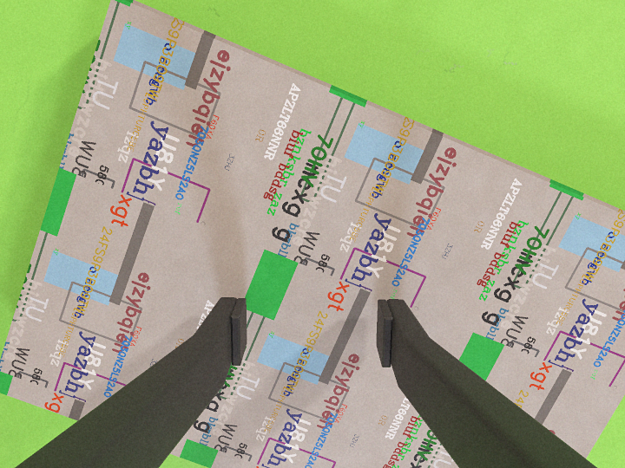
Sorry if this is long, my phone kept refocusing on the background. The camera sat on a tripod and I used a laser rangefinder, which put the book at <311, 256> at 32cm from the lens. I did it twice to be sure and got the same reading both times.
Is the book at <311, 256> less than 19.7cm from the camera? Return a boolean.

False

